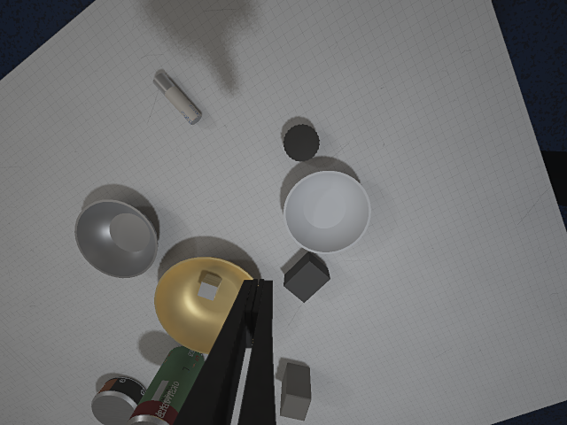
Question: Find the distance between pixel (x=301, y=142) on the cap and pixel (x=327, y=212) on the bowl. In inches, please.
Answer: 4 inches.

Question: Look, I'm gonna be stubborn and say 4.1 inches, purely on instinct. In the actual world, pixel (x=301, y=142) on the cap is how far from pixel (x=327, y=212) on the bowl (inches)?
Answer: 4 inches.

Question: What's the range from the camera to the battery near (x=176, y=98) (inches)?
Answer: 12.4 inches.

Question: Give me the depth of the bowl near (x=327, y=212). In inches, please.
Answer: 14.1 inches.

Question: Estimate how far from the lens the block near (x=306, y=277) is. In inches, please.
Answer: 14 inches.

